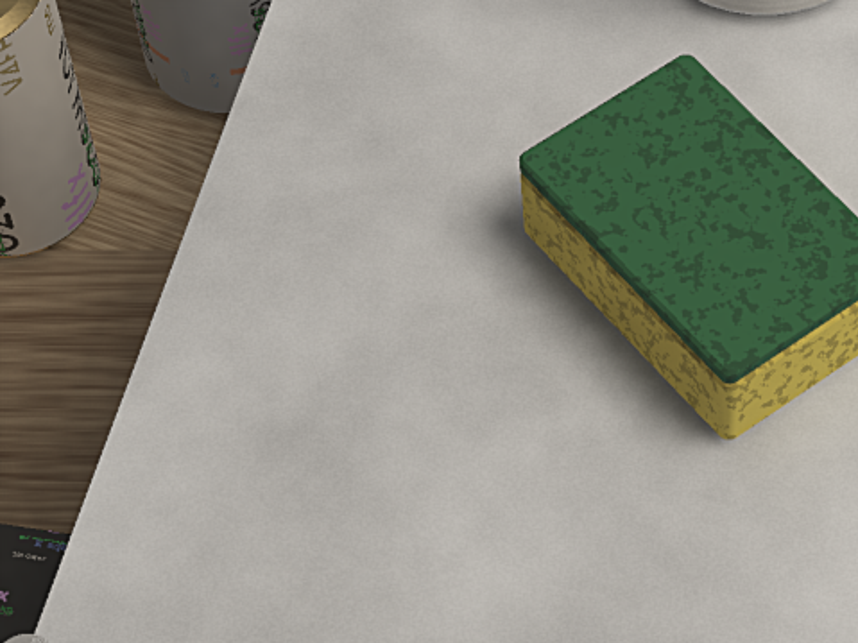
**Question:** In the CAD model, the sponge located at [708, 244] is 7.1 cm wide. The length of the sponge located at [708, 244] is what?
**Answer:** 10.5 cm

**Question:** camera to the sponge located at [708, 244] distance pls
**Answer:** 87.8 cm

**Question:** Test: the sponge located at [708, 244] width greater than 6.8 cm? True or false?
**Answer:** True

